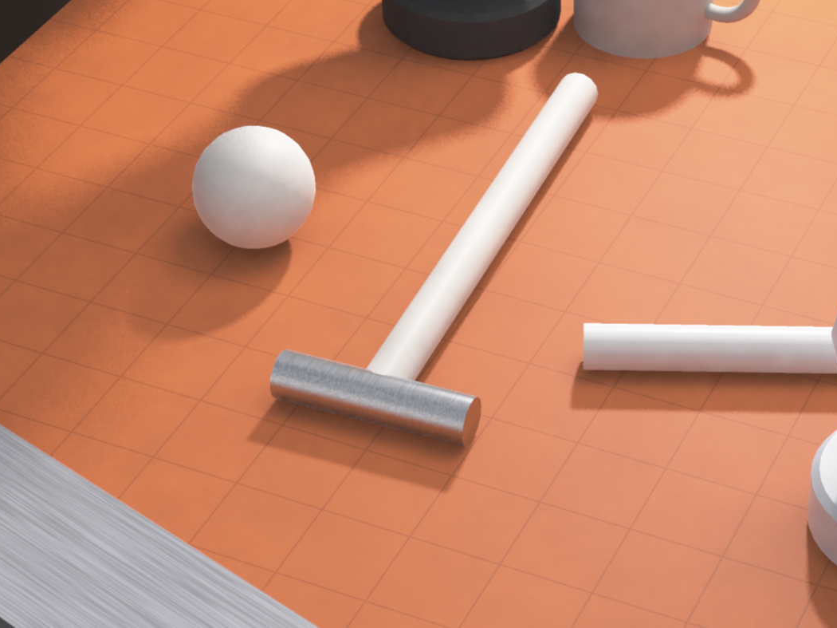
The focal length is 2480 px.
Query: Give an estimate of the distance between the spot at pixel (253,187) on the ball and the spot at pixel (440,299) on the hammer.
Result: Roughly 0.13 m.
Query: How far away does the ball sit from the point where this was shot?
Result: Roughly 1.39 m.
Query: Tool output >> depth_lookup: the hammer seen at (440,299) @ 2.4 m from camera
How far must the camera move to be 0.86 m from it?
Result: 1.54 m.
